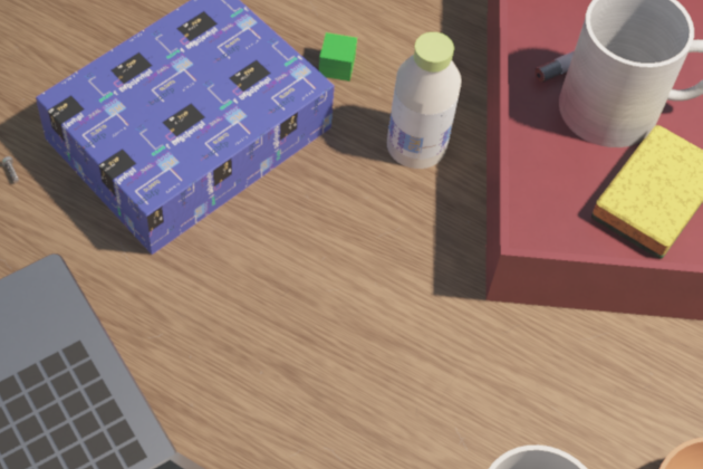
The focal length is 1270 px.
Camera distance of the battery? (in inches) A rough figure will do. 45 inches
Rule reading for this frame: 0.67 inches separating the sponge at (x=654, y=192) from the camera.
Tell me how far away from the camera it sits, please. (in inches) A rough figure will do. 0.67 inches can't be right. It looks like about 41 inches.
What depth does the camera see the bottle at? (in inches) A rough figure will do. 40 inches
